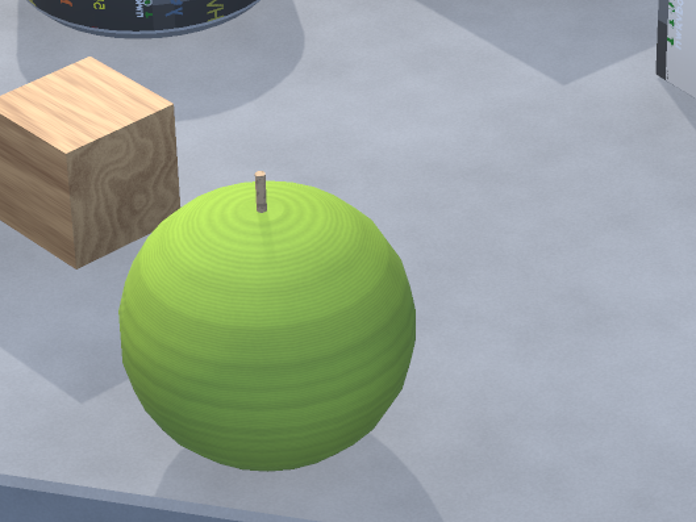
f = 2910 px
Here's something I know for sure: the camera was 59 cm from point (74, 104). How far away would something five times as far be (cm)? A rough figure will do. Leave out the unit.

295

